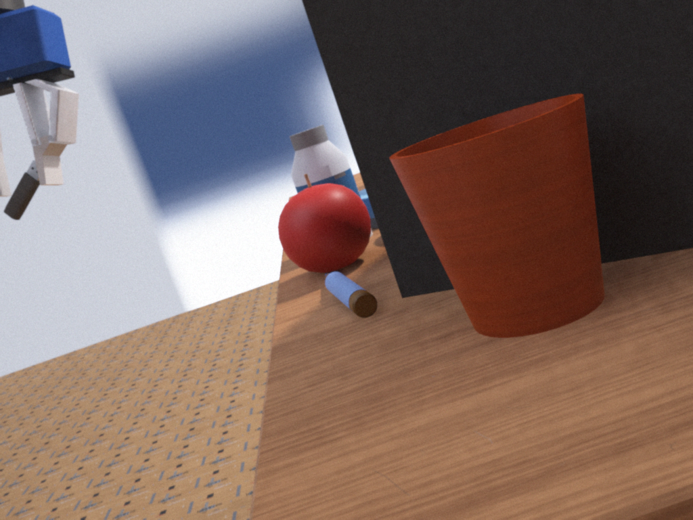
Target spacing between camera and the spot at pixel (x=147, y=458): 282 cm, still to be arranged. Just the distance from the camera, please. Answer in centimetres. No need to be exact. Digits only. 270
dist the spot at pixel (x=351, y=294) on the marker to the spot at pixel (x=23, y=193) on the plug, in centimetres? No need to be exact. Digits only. 34
